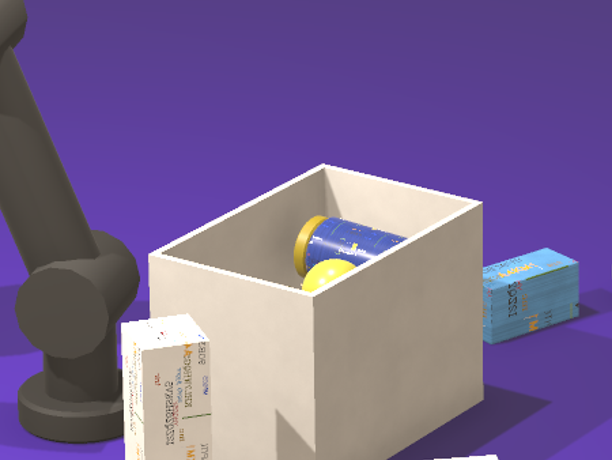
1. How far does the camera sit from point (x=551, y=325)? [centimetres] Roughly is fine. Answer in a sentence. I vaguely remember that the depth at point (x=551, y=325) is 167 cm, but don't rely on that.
The distance from the camera to point (x=551, y=325) is 502 cm.
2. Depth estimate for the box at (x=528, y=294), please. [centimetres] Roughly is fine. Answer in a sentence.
The camera sees the box at (x=528, y=294) at a depth of 498 cm.
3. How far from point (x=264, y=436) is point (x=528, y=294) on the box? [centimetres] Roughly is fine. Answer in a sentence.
Between point (x=528, y=294) on the box and point (x=264, y=436), the distance is 47 cm.
